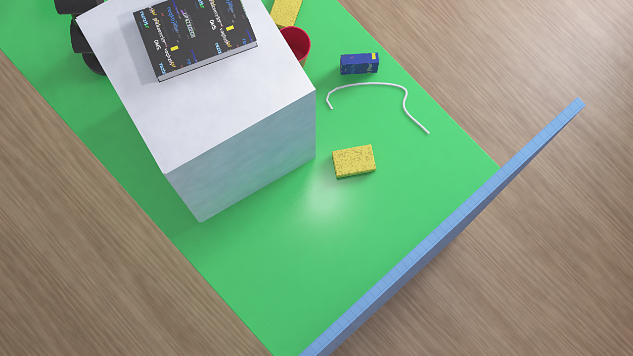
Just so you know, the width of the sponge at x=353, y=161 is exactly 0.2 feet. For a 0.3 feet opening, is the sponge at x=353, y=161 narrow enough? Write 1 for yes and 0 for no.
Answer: 1
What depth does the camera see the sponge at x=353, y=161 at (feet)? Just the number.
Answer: 7
